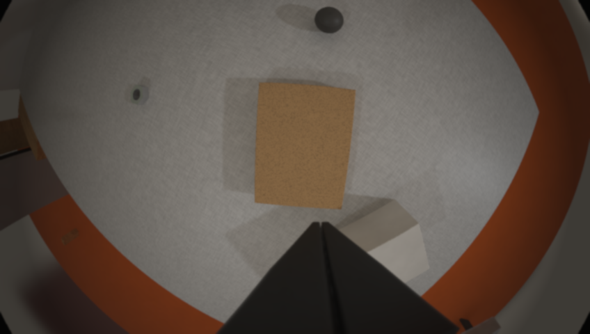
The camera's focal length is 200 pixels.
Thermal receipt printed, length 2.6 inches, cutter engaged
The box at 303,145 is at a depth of 10 inches.
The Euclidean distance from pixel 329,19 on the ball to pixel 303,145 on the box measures 7 inches.
